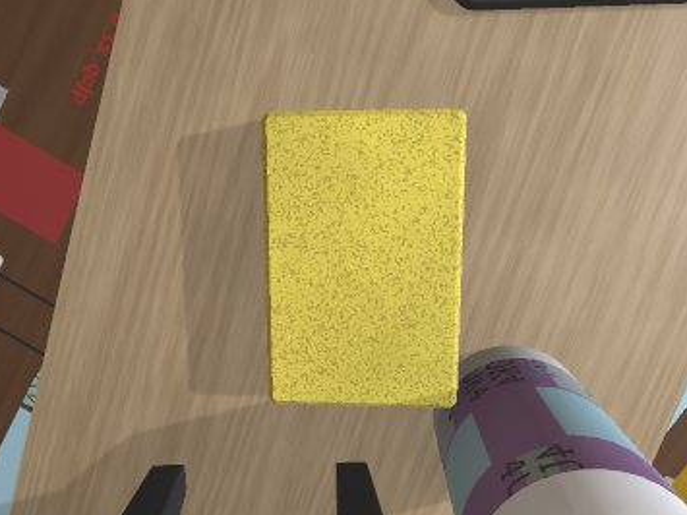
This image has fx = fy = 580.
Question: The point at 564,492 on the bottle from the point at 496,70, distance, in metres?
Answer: Around 0.151 metres.

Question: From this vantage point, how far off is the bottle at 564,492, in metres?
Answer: Around 0.147 metres.

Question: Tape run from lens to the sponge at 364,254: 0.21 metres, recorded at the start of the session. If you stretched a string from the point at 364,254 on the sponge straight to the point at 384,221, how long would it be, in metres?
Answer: Around 0.014 metres.

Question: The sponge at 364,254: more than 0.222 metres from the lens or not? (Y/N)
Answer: N.

